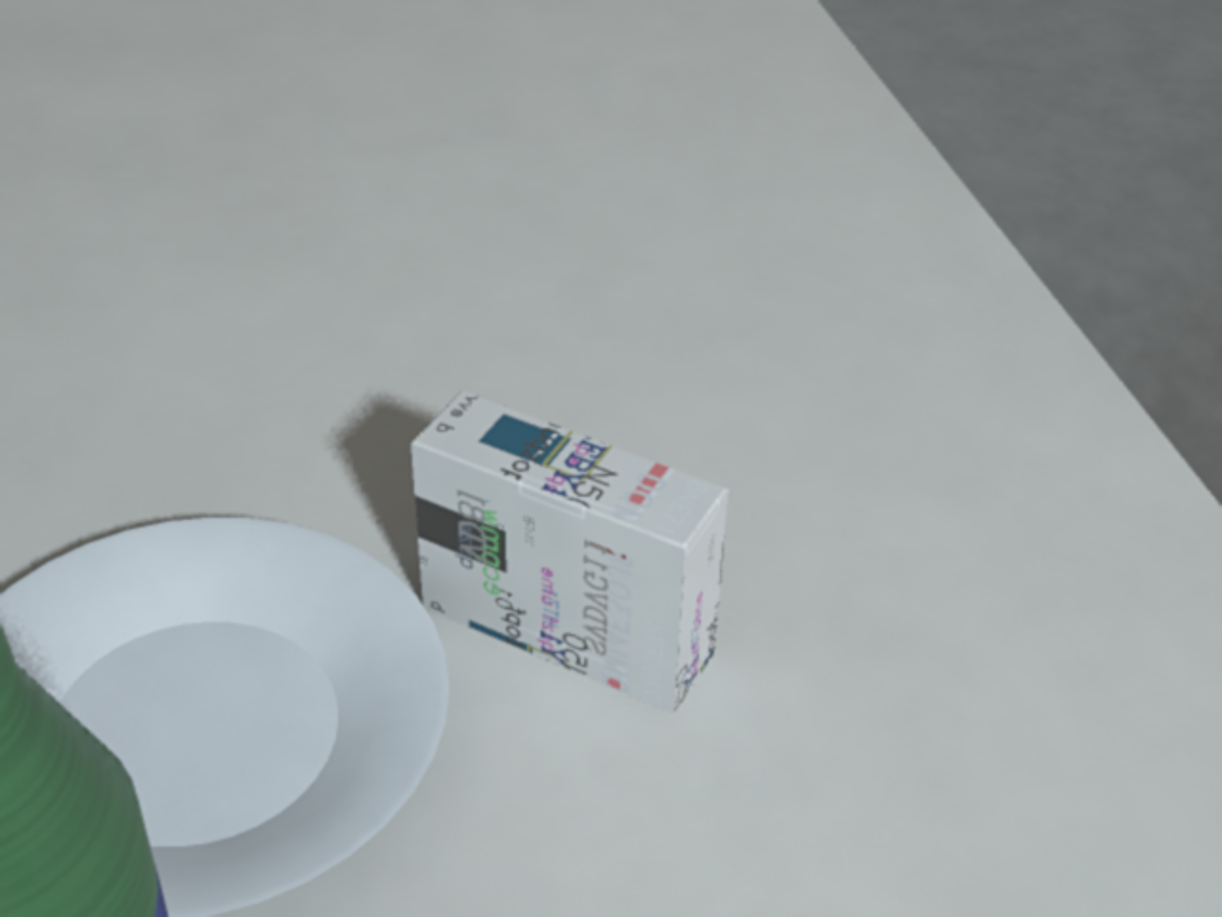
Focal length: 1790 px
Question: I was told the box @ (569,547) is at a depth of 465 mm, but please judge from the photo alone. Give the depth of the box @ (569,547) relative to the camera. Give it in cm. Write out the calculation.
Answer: Real size: about 9.7 cm
Edges: (415, 494), (717, 607)
Apparent size = sqrt((717 - 415)^2 + (607 - 494)^2) = 322 px
Depth = focal length * real size / apparent size = 1790 * 9.7 / 322 = 53.9 cm
